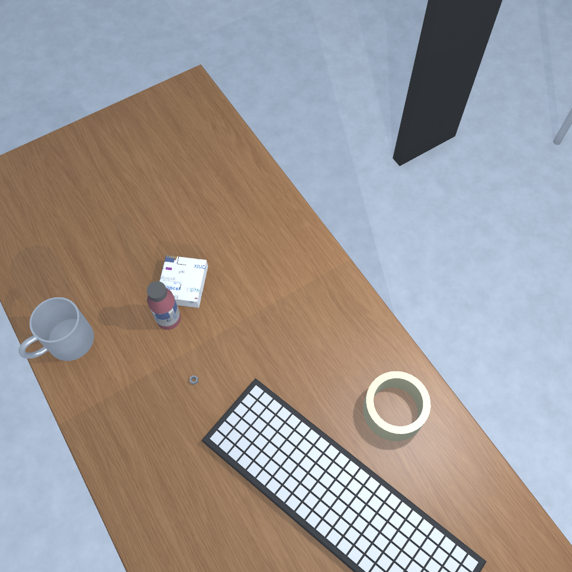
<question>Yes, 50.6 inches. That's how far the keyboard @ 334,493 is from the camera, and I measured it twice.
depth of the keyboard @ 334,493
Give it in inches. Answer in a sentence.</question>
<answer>The keyboard @ 334,493 sits 50.6 inches from the camera.</answer>
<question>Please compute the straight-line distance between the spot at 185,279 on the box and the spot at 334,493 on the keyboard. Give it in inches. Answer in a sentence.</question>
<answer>The distance from the spot at 185,279 on the box to the spot at 334,493 on the keyboard is 23 inches.</answer>
